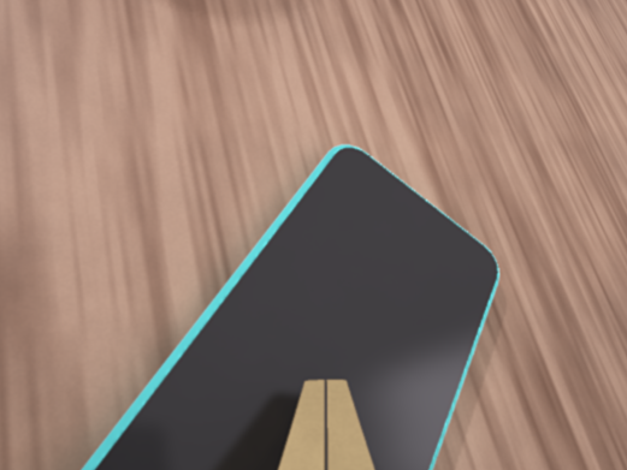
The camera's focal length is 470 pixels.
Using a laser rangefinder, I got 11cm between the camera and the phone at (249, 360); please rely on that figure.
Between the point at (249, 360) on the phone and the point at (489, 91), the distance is 16cm.
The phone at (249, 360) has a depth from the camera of 11cm.
